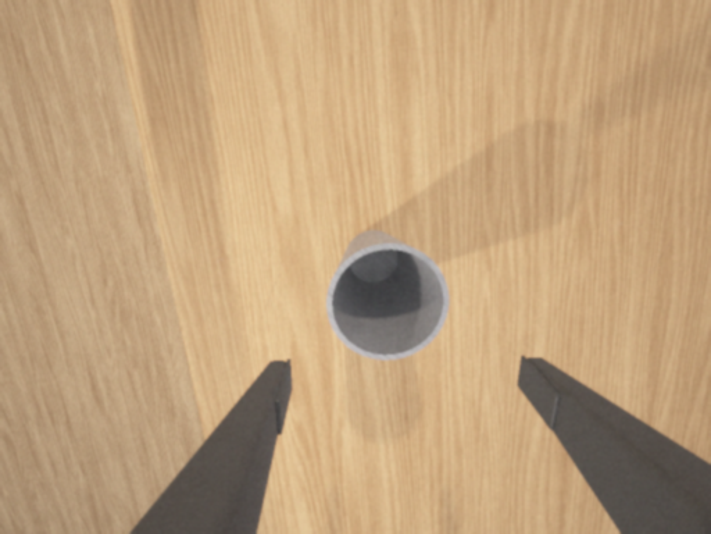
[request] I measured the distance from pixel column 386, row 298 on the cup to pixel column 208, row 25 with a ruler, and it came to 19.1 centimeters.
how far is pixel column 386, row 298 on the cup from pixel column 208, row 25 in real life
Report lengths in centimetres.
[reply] It comes to 19.1 centimeters.
